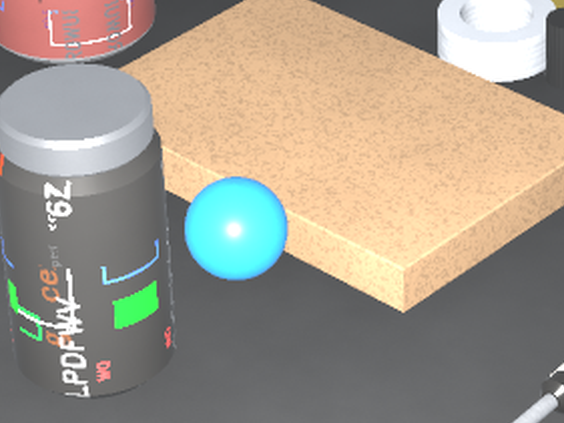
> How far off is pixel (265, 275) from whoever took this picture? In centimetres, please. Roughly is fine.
113 cm.
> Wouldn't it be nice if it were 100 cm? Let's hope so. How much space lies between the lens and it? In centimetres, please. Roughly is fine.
113 cm.
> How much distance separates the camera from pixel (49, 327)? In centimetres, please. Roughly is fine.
105 cm.
